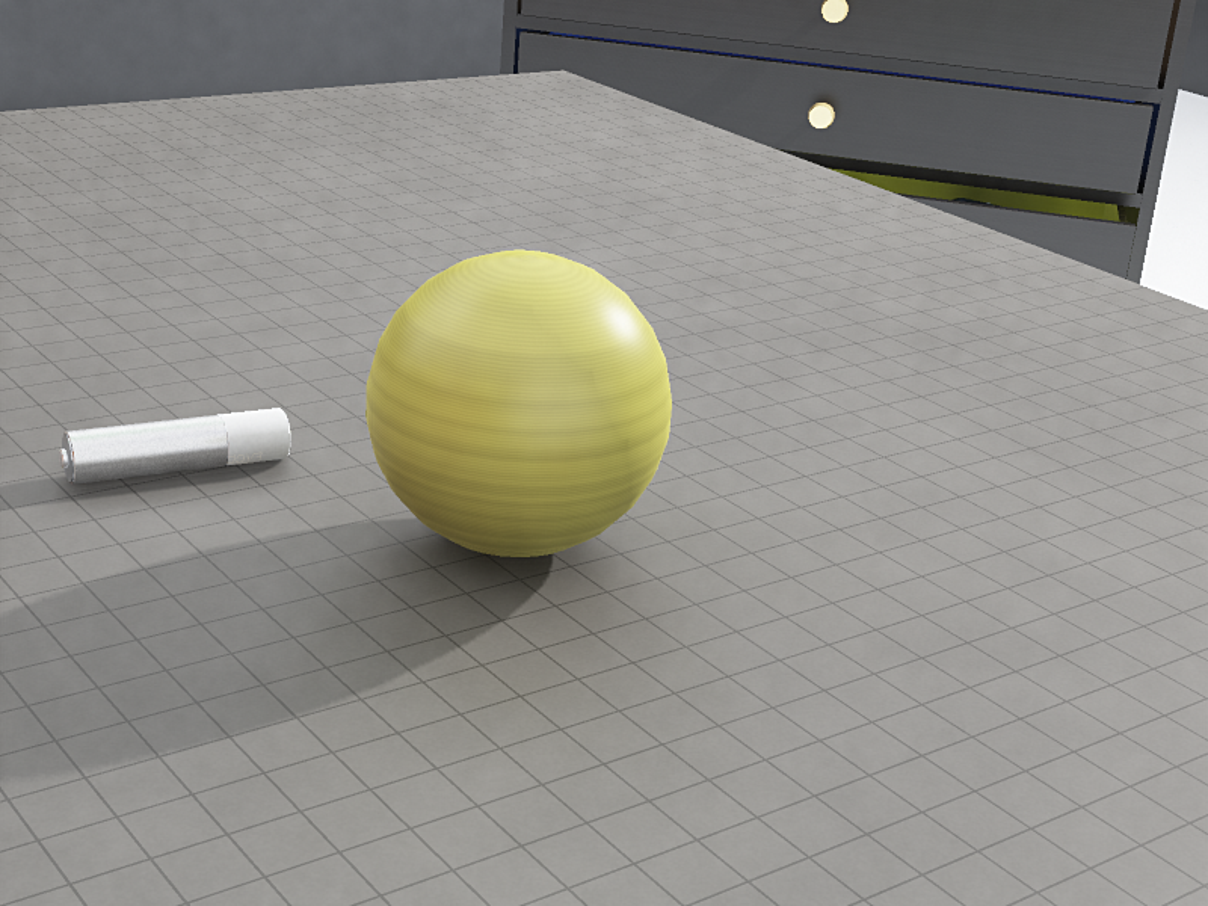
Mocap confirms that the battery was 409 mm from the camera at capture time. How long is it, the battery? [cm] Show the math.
Depth = 40.9 cm (from the question)
Edge pixels: (59, 459), (290, 433)
Size in the image = sqrt((290 - 59)**2 + (459 - 433)**2) = 232 px
Focal length ~ 1890 px
Actual size = depth * size in the image / focal length = 40.9 * 232 / 1890 = 5.0 cm
